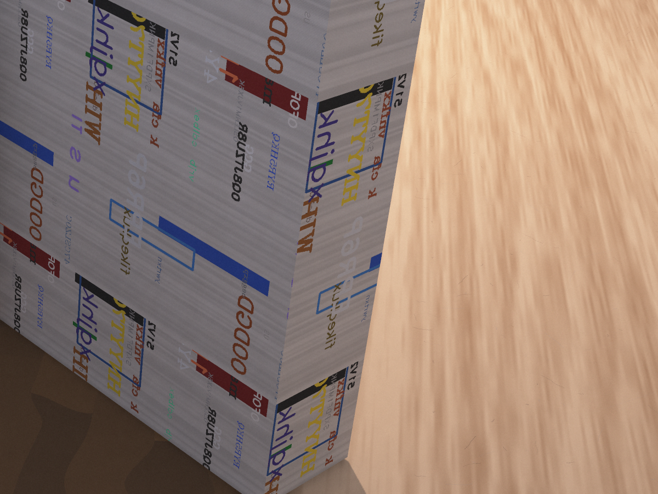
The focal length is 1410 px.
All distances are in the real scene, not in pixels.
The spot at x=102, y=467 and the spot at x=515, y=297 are 27.7cm apart.
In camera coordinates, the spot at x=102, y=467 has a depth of 61.8cm.
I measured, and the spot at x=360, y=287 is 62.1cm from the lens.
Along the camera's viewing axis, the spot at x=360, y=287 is 62.1cm out.
